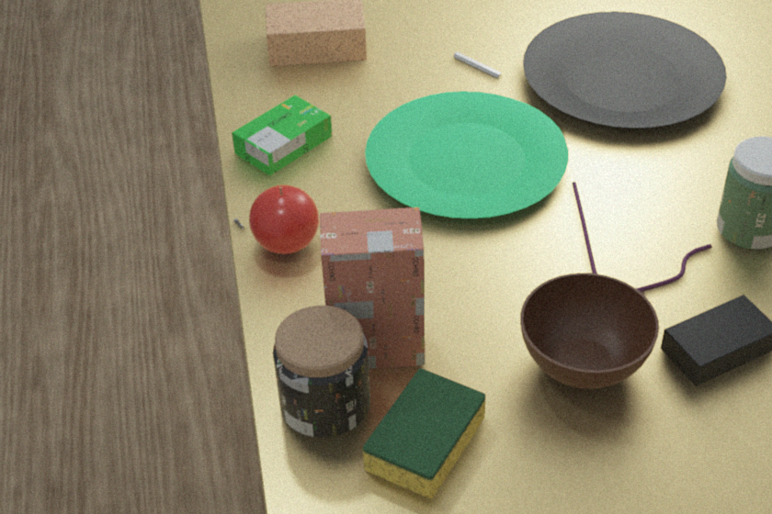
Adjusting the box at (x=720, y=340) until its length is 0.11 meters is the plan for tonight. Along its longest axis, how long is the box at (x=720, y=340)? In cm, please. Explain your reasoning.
Distance from the camera ≈ 125.8 cm
Endpoints: (672, 361), (766, 317)
Span in pixels = √((766 − 672)² + (361 − 317)²) = 104 px
Focal length ≈ 1220 px
Physical span = distance from the camera × span in pixels / focal length = 125.8 × 104 / 1220 = 10.7 cm
